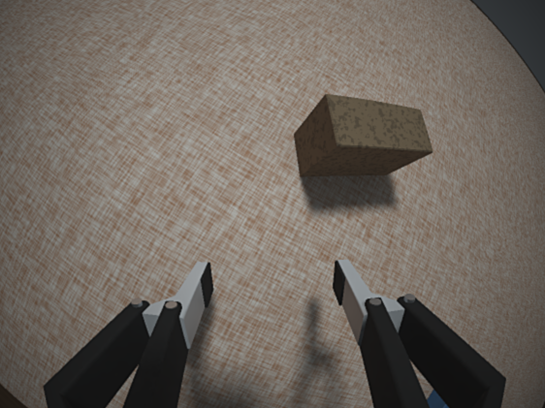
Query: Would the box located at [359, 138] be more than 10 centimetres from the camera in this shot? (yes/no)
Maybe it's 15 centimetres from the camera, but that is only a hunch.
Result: Yes
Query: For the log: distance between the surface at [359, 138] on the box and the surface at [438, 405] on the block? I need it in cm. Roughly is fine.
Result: 25
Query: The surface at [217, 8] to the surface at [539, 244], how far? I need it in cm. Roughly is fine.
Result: 58
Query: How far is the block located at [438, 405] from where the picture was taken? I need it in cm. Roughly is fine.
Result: 17
